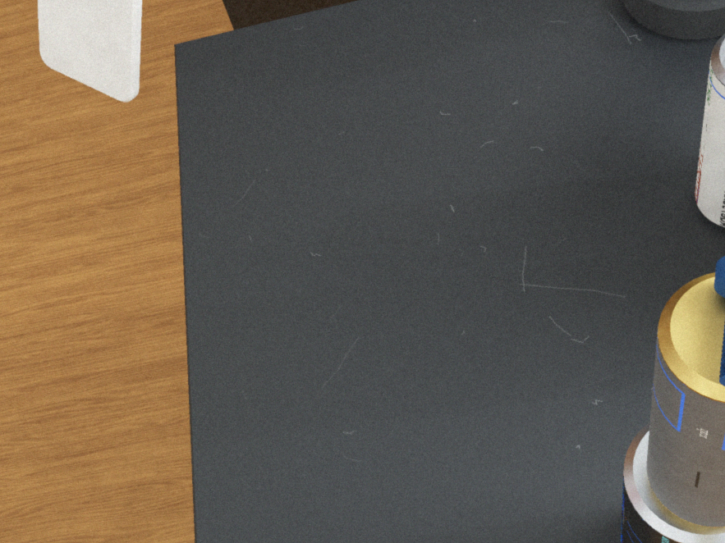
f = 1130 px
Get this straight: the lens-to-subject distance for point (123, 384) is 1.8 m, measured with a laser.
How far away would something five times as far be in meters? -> 9 m
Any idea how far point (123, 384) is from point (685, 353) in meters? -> roughly 1.453 m
